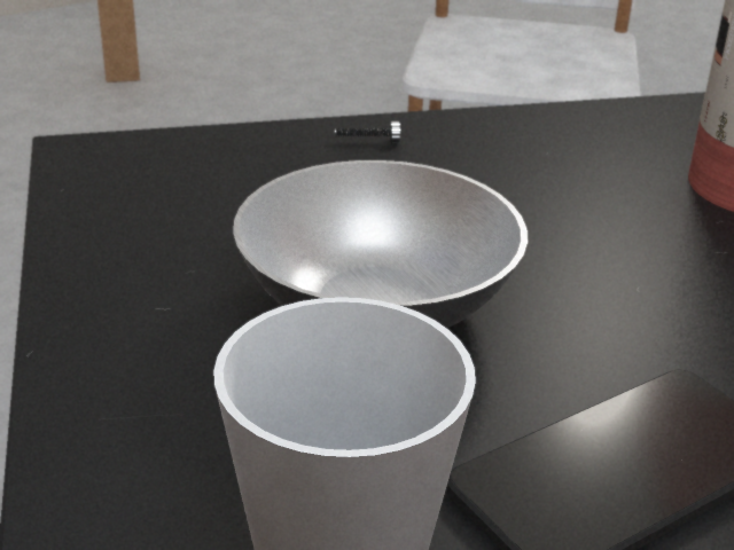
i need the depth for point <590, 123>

30 inches.

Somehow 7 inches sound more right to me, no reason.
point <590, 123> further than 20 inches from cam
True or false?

True.

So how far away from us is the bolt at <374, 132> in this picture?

28 inches.

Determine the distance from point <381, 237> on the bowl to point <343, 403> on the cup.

8 inches.

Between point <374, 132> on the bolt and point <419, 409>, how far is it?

14 inches.

